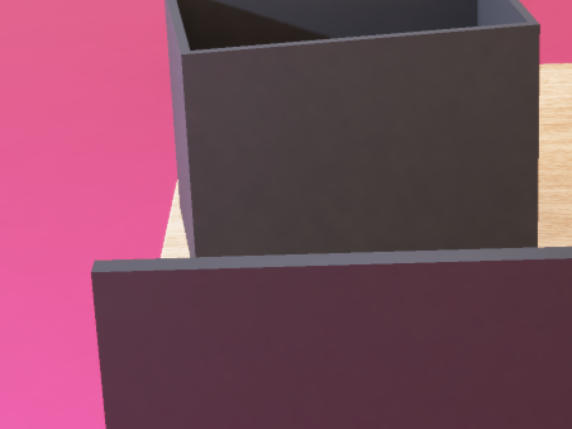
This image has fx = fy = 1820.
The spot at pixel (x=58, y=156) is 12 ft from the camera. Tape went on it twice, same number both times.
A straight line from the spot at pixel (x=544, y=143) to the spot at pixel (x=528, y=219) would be 1 ft long.
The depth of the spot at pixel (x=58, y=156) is 12 ft.
